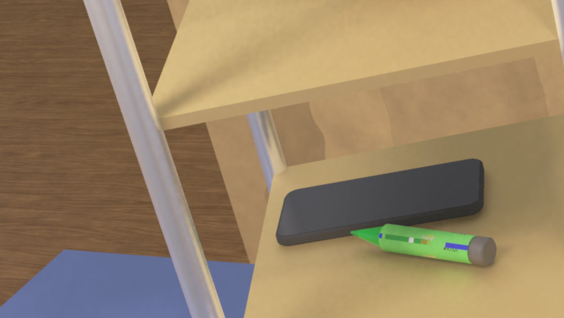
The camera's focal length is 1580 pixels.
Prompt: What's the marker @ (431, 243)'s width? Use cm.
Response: 1.8 cm

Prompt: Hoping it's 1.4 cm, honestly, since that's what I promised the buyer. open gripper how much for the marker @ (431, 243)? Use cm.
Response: 1.8 cm

